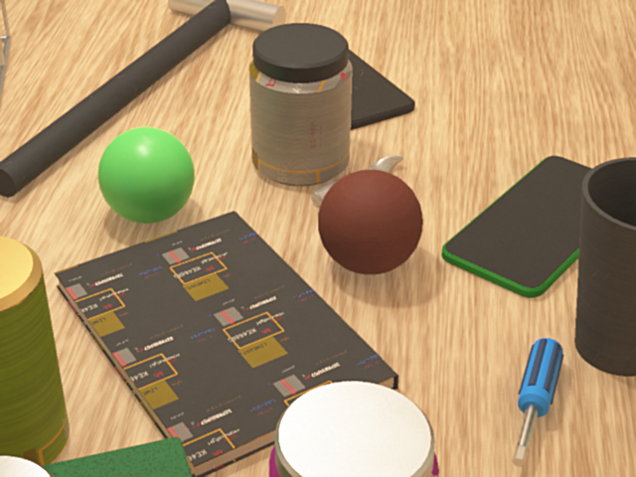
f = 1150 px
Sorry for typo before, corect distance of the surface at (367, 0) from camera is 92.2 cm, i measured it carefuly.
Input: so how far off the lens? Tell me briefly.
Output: The answer is 92.2 cm.
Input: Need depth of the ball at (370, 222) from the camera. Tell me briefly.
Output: The depth is 59.8 cm.
